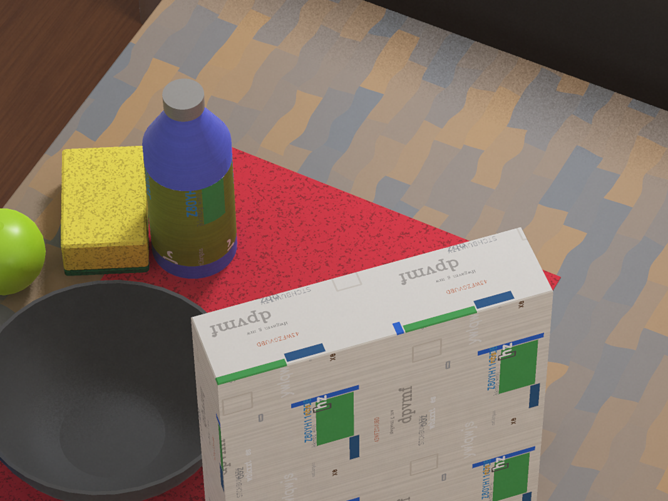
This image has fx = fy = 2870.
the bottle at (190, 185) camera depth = 2.1 m
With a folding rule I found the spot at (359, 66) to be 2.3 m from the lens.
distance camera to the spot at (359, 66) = 2.3 m
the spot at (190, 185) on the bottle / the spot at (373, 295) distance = 0.3 m
